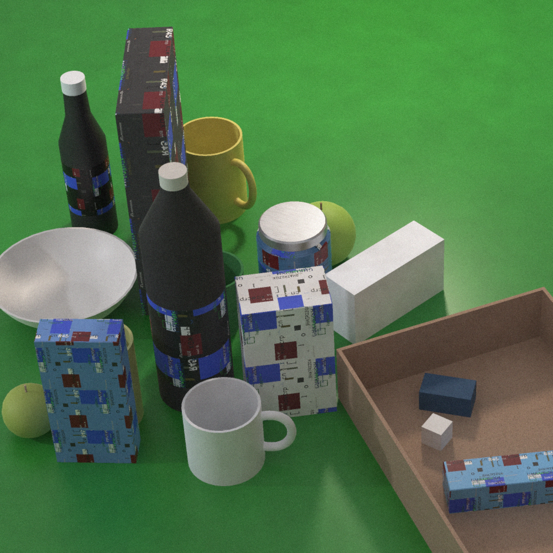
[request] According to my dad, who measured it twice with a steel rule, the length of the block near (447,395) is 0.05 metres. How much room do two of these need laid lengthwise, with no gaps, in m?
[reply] 0.1 metres.
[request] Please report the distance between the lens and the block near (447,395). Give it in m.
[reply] 1.49 metres.
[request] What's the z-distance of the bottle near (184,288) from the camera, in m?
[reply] 1.43 metres.
